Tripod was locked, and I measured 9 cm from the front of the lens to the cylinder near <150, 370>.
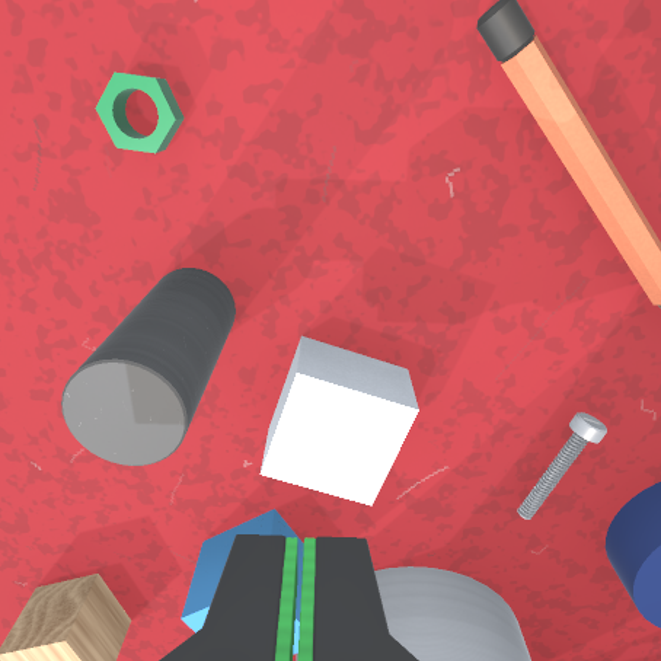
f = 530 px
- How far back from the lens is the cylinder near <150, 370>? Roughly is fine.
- 9 cm
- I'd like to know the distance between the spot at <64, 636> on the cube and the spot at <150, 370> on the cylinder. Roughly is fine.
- 13 cm
